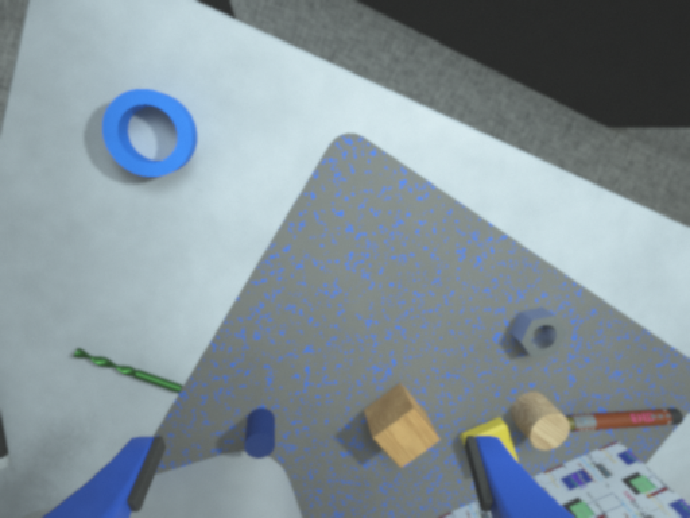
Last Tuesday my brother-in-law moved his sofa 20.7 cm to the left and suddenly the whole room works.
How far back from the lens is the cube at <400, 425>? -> Approximately 31.2 cm.
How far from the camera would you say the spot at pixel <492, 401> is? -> Approximately 36.3 cm.
